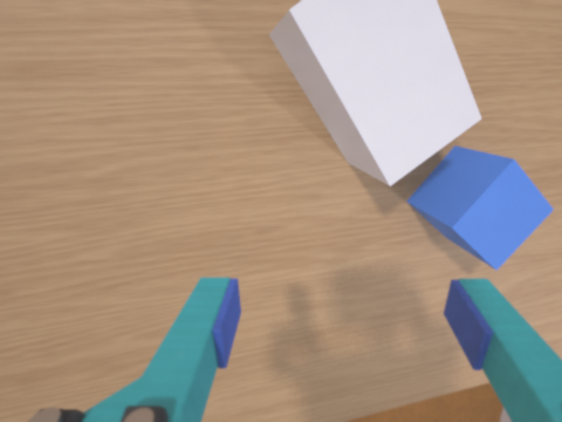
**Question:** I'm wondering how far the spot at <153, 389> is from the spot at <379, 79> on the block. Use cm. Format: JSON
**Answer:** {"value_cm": 11.9}

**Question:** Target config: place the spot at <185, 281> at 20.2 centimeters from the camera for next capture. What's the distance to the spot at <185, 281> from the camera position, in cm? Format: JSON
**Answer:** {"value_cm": 19.4}

